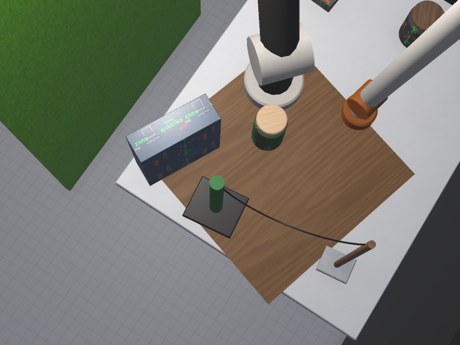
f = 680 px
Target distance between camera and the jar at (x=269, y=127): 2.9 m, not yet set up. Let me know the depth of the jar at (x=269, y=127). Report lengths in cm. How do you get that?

Actual size ≈ 6.3 cm
Opposite edges: (254, 122), (284, 133)
Apparent size = √((284 − 254)² + (133 − 122)²) = 32 px
Depth = focal length × actual size / apparent size = 680 × 6.3 / 32 = 133.9 cm
